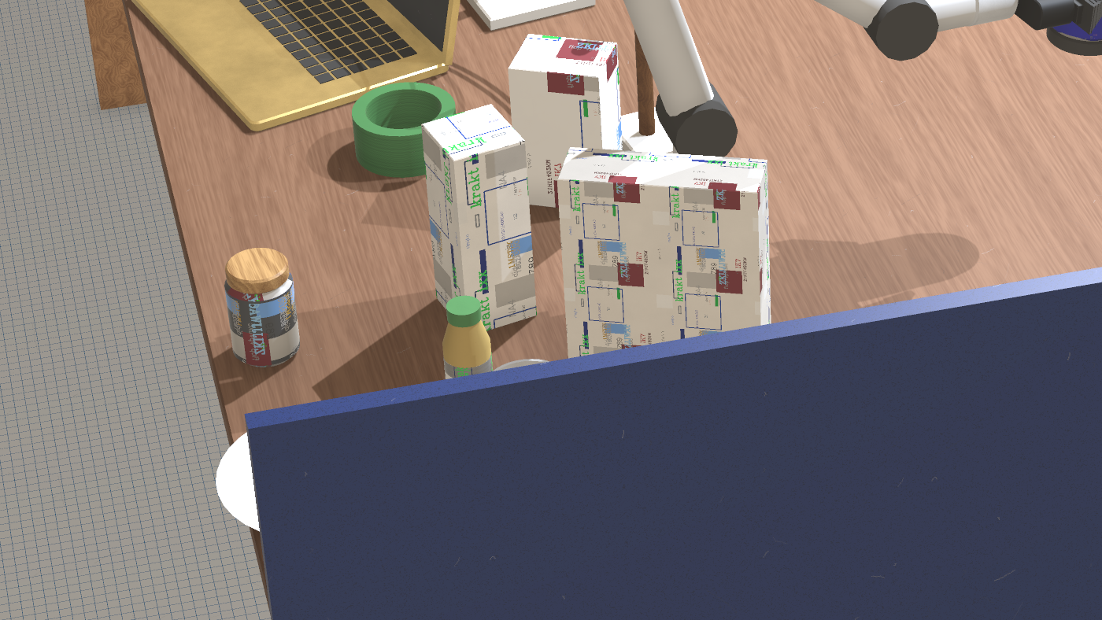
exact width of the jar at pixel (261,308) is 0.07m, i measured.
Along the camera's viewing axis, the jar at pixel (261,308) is 3.59m out.
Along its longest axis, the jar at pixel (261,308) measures 0.12m.
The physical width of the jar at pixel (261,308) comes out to 0.07m.
